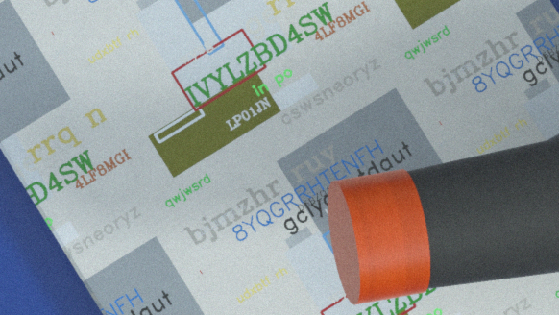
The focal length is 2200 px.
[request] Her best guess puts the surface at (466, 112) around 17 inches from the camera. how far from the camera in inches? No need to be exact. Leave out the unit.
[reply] 23
